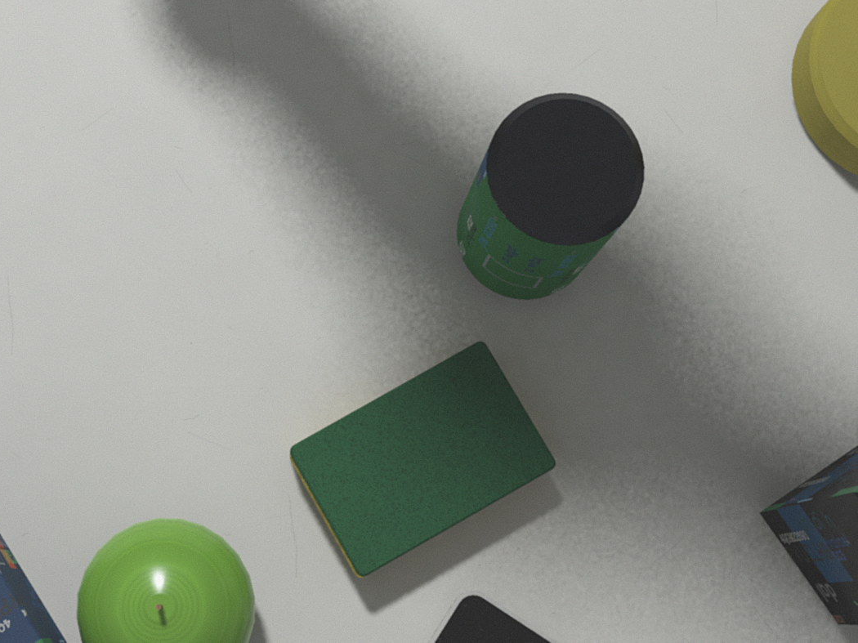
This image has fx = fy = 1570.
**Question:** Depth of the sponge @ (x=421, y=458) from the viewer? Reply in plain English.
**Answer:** That's 72.3 cm.

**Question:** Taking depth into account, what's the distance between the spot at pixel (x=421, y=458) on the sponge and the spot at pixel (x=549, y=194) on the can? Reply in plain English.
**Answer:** Close to 14.5 cm.

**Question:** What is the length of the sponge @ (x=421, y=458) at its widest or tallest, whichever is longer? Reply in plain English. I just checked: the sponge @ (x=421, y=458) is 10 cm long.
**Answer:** The answer is 10 cm.

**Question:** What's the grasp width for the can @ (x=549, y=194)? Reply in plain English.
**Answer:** 5.9 cm

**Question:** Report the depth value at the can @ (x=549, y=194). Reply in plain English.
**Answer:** The camera is 61.1 cm from the can @ (x=549, y=194).

